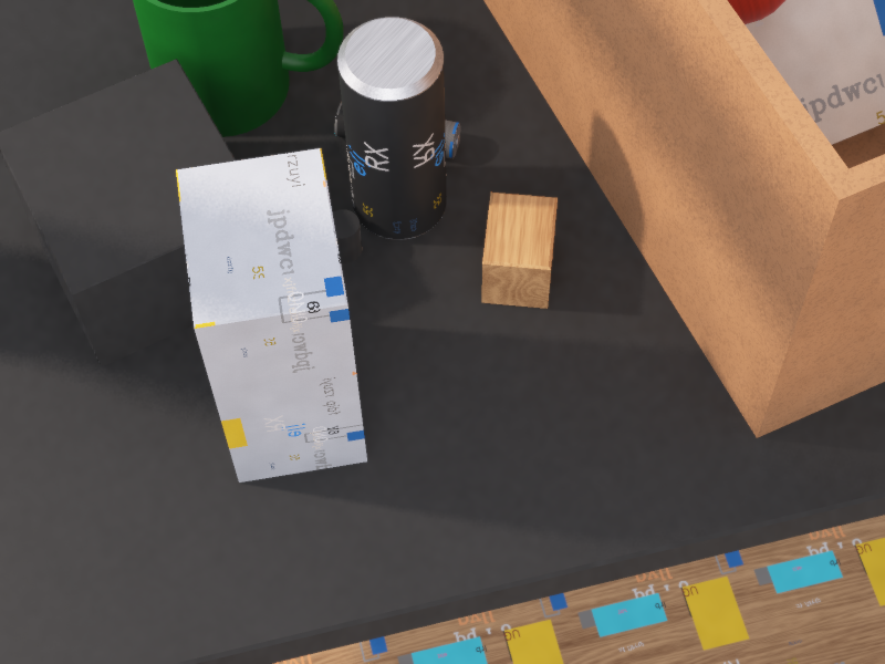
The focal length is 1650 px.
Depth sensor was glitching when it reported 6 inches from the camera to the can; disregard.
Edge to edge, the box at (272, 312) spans 3 inches.
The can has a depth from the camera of 33 inches.
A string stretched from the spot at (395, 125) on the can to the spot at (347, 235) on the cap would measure 4 inches.
